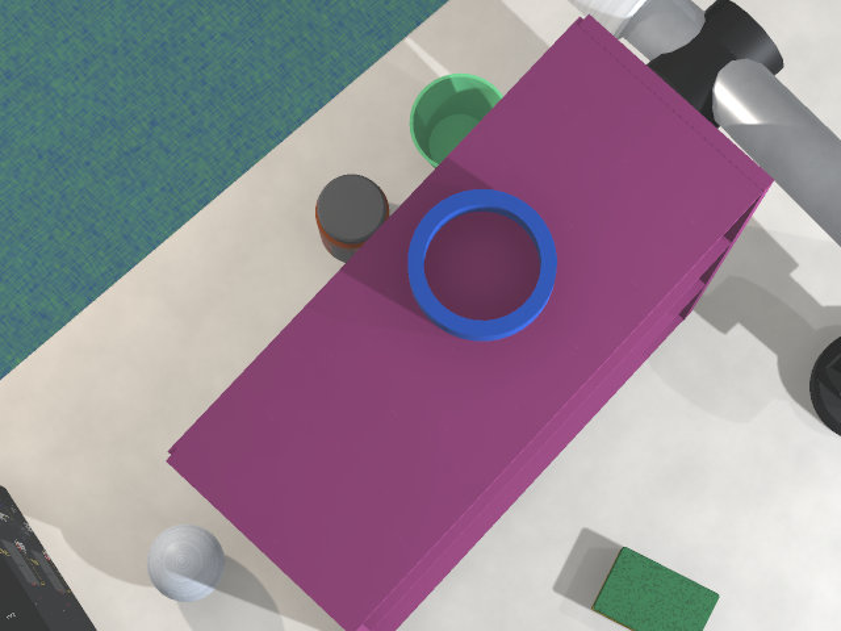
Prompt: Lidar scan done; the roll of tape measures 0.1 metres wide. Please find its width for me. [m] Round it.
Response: 0.1 metres

